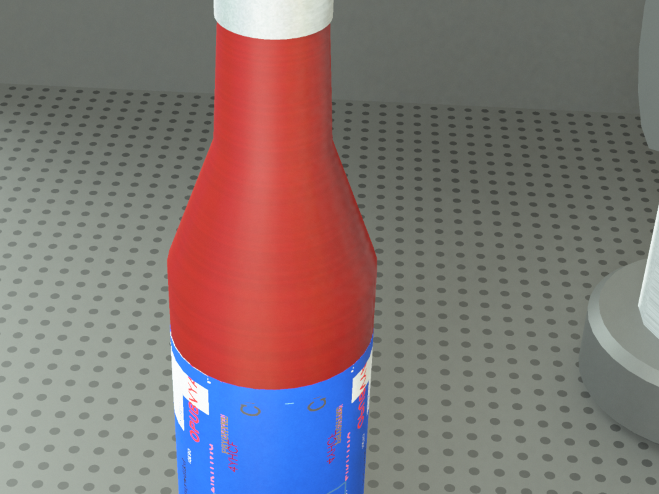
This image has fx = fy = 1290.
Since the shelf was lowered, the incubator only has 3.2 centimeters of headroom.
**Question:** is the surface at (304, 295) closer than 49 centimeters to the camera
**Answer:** Yes.

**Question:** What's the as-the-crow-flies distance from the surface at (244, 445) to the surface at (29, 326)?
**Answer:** Around 21.9 centimeters, point to point.

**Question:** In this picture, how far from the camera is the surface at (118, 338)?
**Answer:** It's 55.6 centimeters away.

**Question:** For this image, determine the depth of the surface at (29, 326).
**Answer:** The camera is 56 centimeters from the surface at (29, 326).

